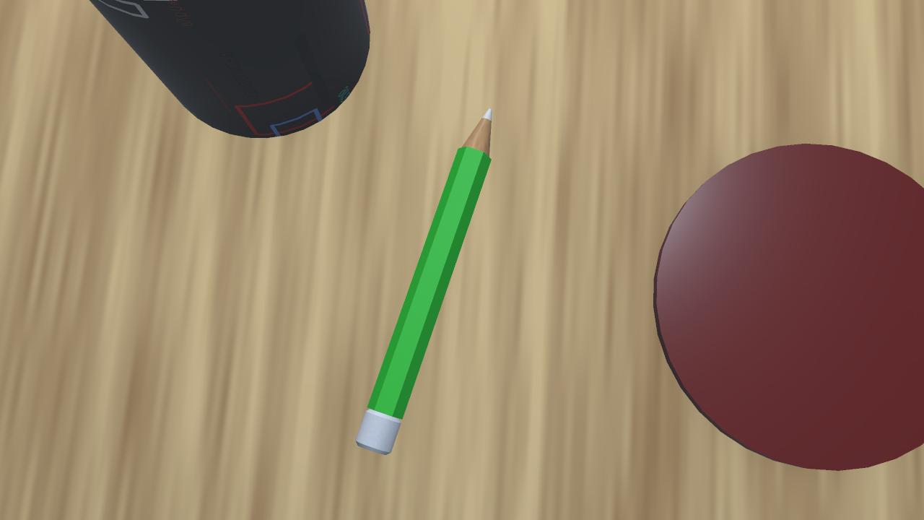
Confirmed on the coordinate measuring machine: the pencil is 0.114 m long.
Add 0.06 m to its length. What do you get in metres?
0.174 m
